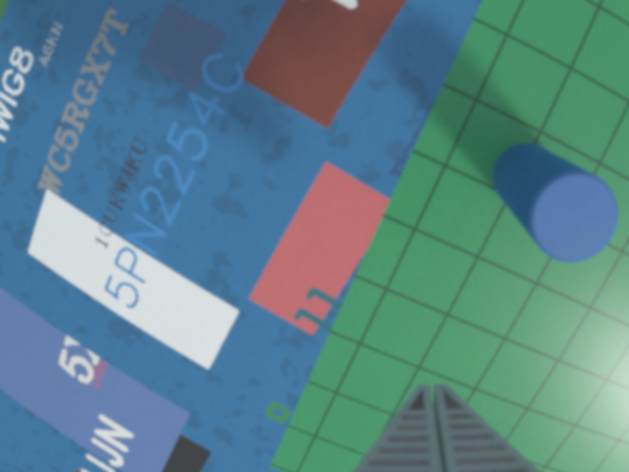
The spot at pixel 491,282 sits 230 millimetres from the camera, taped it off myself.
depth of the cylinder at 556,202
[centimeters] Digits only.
14.6

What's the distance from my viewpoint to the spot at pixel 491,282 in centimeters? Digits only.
23

